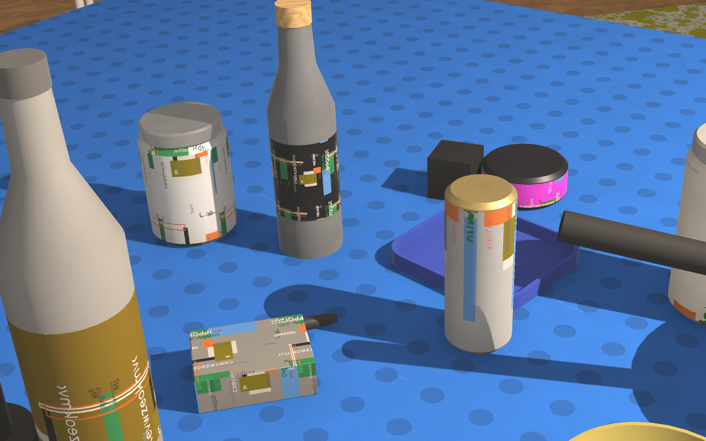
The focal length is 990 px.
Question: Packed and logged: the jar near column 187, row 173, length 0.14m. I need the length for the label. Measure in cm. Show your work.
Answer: Actual span = 14.0 cm (from the question)
So the length is 14.0 cm.
